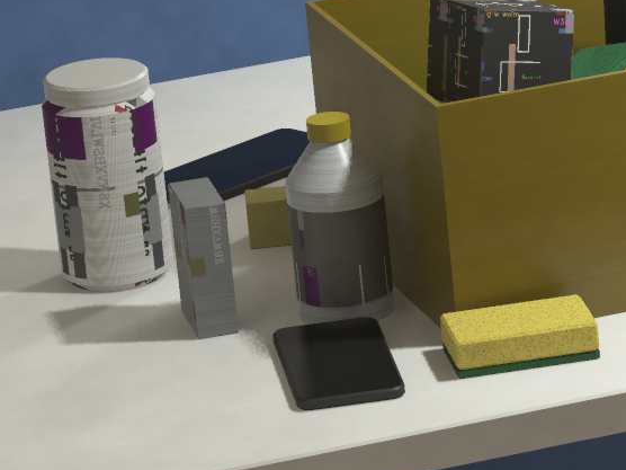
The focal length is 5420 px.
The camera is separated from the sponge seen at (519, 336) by 11.9 feet.
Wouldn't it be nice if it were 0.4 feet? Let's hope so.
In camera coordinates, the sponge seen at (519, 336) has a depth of 11.9 feet.
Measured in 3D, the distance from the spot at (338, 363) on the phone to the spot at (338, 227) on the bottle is 0.4 feet.
